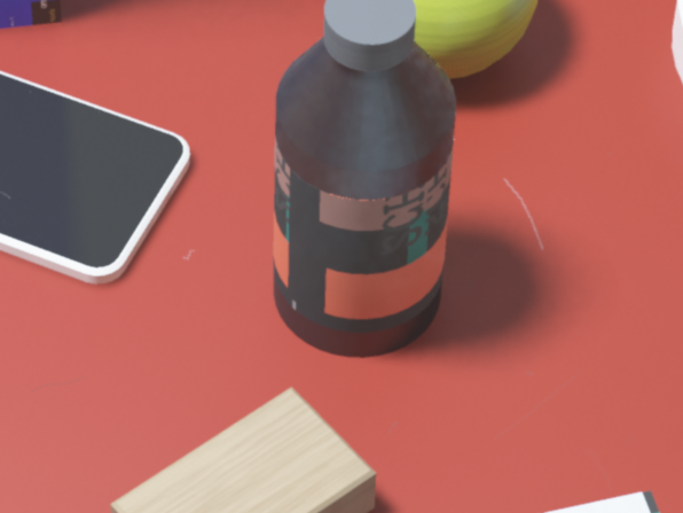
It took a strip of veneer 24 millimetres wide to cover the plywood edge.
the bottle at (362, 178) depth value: 1019 millimetres.
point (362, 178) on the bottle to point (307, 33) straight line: 186 millimetres.
